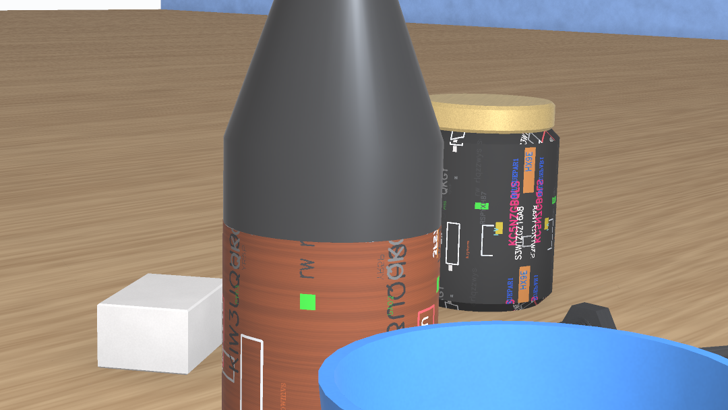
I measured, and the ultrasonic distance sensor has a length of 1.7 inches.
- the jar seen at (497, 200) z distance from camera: 28.1 inches.
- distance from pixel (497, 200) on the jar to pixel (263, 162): 15.3 inches.
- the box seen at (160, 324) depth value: 23.7 inches.
